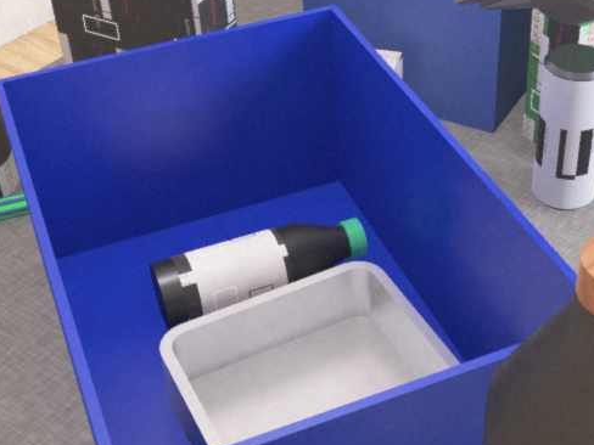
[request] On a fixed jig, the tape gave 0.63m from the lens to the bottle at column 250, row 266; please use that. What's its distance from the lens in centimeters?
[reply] 63 cm.
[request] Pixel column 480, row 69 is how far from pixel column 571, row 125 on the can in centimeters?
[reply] 11.6 cm.
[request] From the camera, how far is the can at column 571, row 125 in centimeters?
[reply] 66.3 cm.
